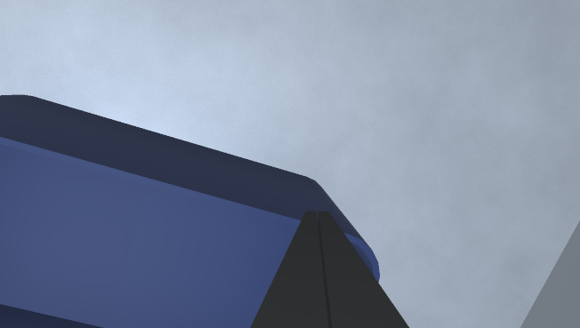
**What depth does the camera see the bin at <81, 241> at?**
21.5 cm

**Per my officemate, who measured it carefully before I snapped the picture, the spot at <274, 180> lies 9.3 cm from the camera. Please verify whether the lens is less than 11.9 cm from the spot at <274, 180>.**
yes

